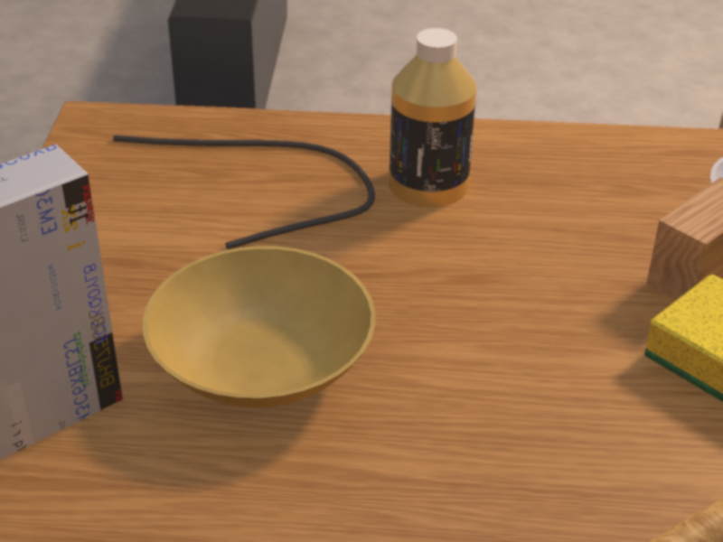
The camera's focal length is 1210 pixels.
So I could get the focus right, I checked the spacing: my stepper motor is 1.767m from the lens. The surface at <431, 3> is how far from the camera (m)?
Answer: 2.845m
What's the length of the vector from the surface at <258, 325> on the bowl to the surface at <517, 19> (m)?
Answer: 2.082m
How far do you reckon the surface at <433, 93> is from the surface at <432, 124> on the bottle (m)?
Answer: 0.024m
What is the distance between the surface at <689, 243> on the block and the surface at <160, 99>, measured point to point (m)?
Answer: 1.792m
